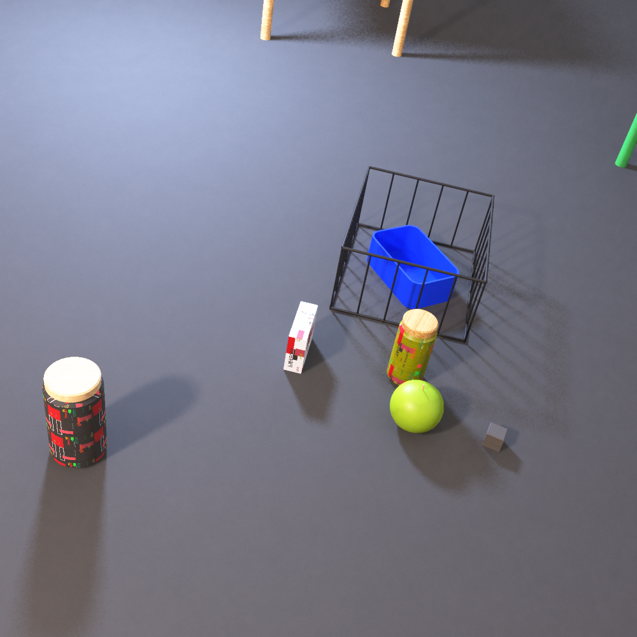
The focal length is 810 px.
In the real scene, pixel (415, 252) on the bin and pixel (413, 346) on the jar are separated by 38.2 centimeters, point to point.
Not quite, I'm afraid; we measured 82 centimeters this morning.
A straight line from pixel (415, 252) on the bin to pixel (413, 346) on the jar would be 82 centimeters long.
